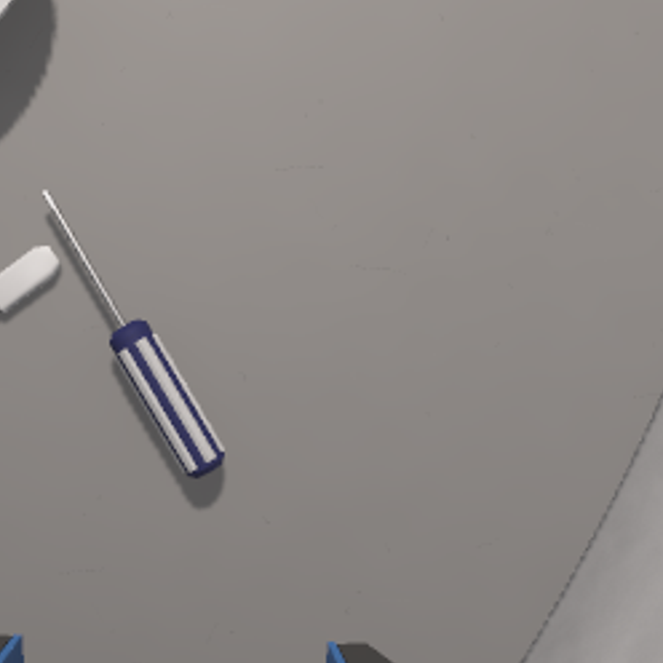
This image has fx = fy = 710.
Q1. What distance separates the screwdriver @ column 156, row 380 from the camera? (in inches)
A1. 12.5 inches, roughly.

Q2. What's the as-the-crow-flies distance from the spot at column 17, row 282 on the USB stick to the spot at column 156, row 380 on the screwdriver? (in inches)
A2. About 3.4 inches apart.

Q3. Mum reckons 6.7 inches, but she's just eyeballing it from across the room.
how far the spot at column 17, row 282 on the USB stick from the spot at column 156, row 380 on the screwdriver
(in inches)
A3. Estimated: 3.4 inches.

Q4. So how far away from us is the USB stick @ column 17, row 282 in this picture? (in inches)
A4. I'd estimate 12.7 inches.

